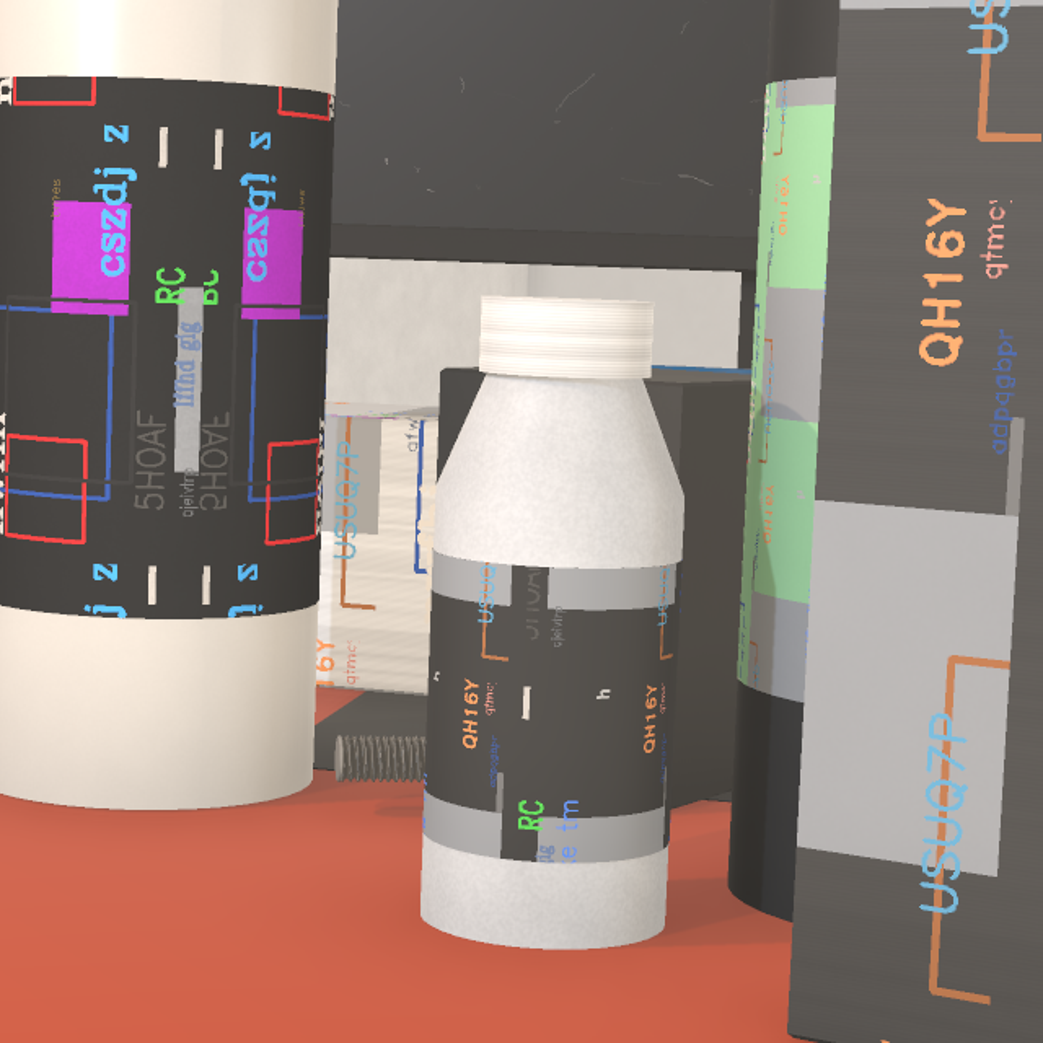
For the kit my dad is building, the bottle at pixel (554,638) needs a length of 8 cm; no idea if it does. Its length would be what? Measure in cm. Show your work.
Distance ~ 44.1 cm
Edge pixels: (543, 947), (567, 299)
Size in the image = sqrt((567 - 543)**2 + (947 - 299)**2) = 648 px
Focal length ~ 2600 px
Physical size = distance * size in the image / focal length = 44.1 * 648 / 2600 = 11.0 cm
